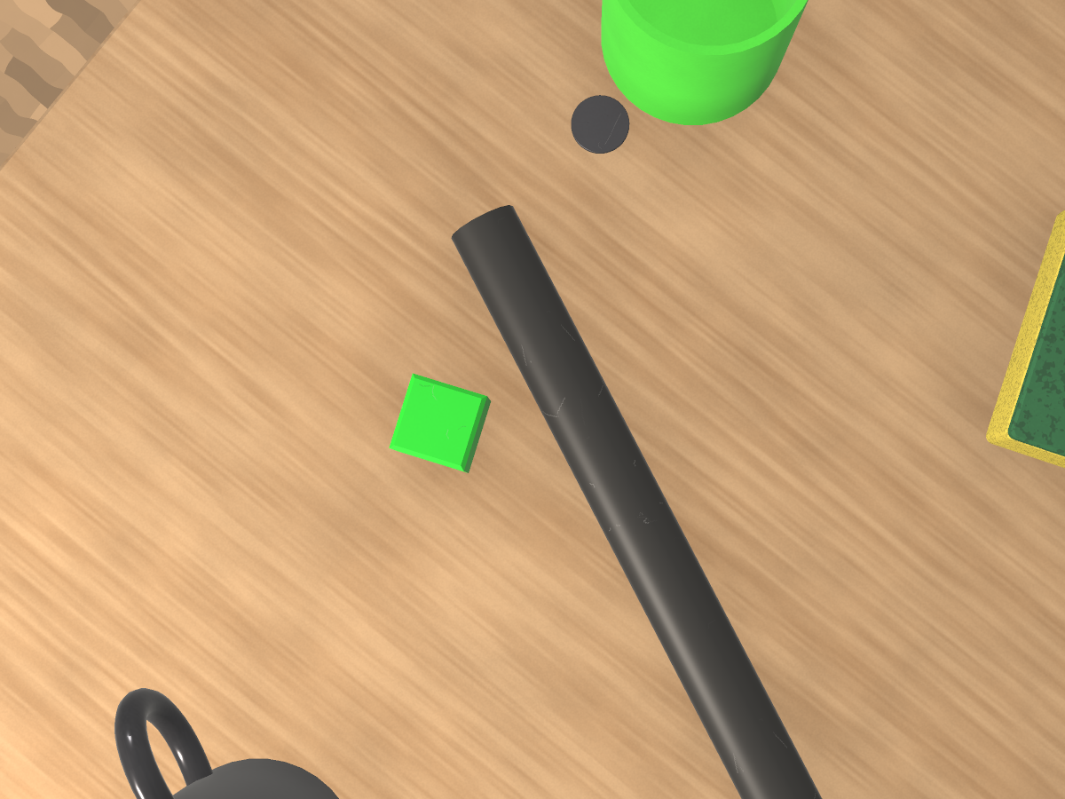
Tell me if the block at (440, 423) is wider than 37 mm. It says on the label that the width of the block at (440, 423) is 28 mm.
no

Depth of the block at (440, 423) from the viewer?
561 mm

